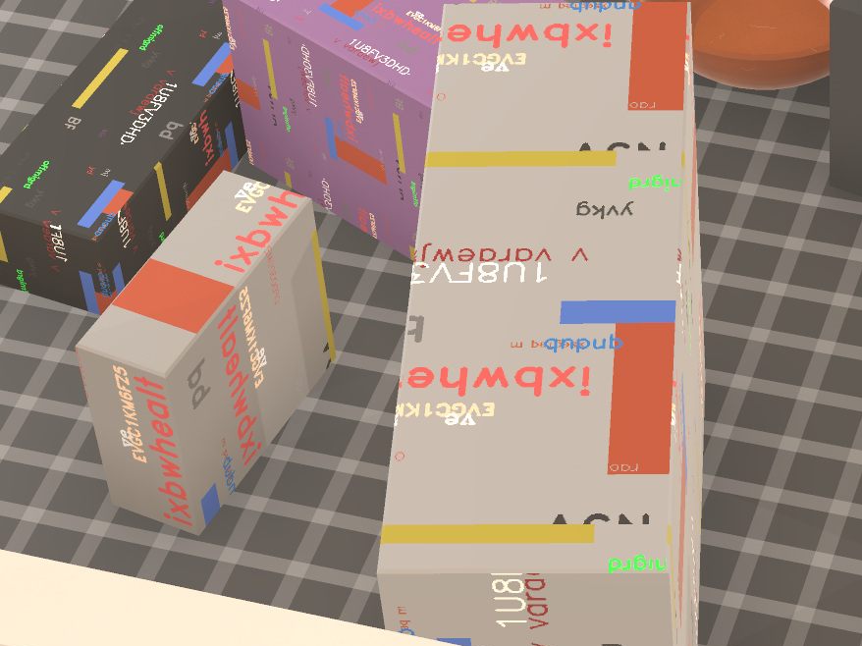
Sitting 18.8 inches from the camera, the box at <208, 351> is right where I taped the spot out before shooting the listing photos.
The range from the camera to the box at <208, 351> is 18.8 inches.
